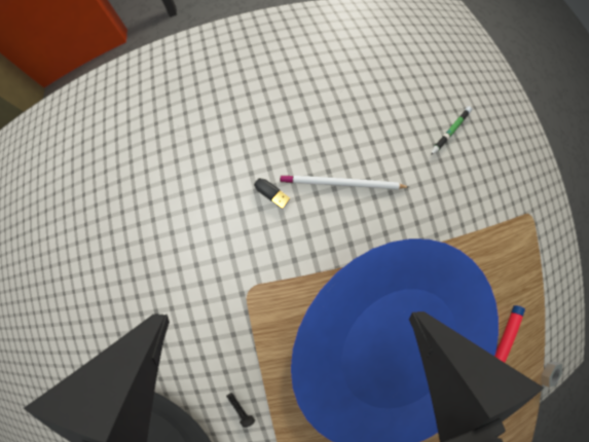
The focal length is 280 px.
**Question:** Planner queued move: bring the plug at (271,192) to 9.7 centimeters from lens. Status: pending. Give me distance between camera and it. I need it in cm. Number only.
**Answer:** 25.4

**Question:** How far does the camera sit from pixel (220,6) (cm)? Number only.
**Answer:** 126.4

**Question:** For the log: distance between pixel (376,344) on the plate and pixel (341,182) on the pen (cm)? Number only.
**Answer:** 15.9

